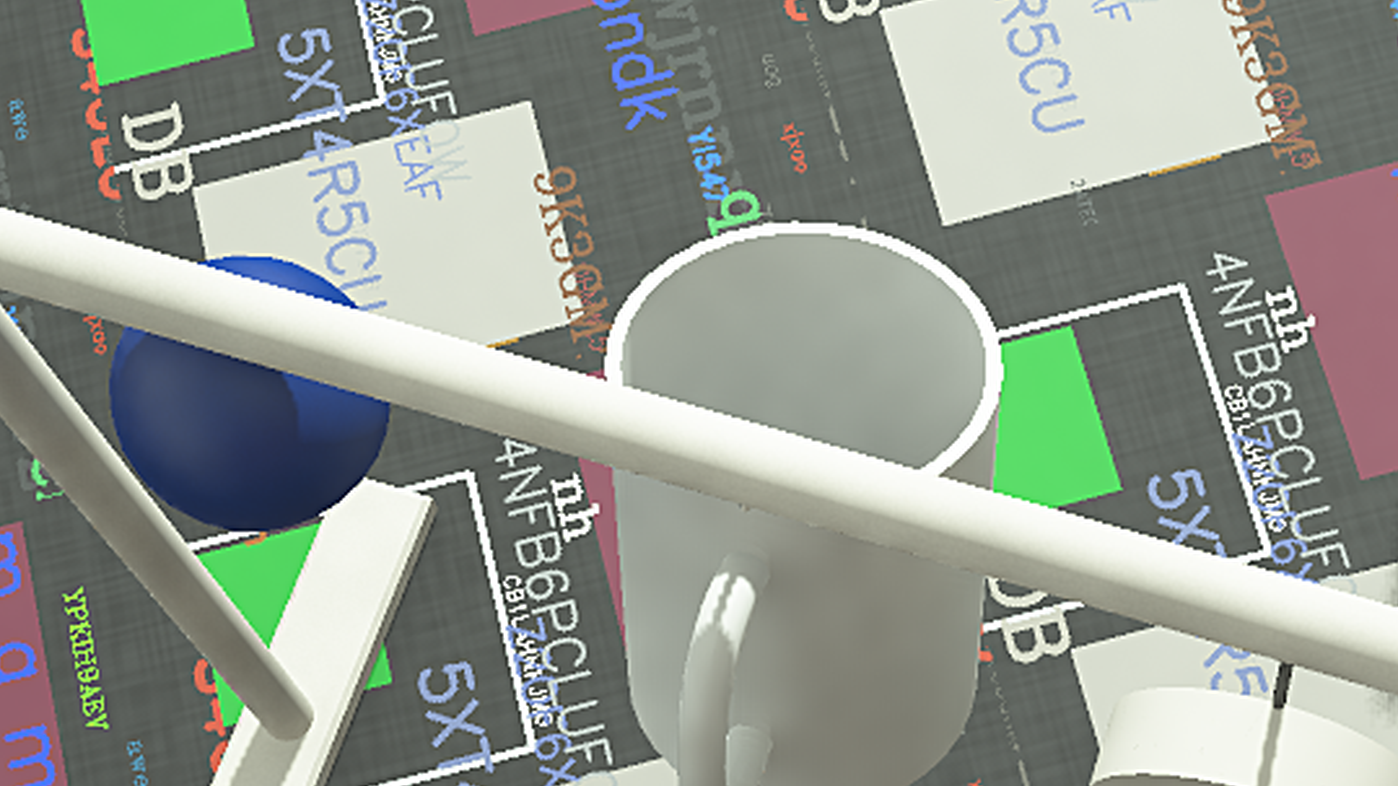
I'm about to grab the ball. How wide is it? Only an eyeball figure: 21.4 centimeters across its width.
The ball: about 5.1 centimeters.
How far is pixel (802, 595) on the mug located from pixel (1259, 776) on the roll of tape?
About 9.9 centimeters, straight-line.
